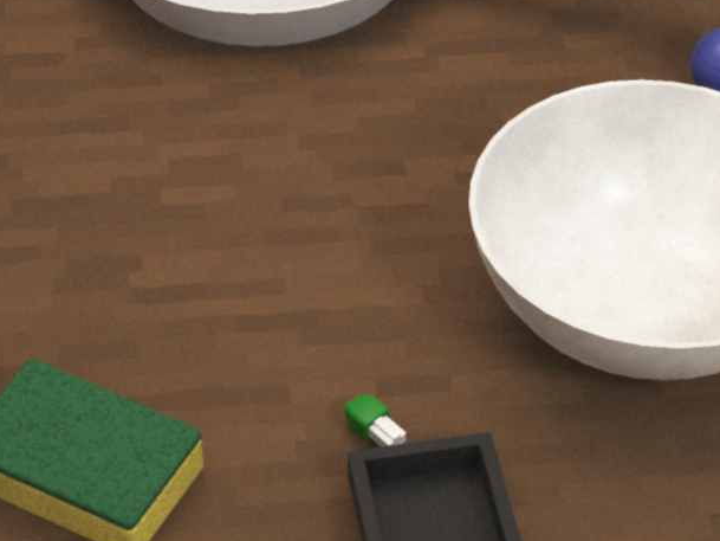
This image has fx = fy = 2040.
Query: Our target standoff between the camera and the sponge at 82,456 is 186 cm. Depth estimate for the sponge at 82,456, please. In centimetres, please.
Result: 98.2
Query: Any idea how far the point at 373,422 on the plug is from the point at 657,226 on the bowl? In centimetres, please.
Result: 21.2
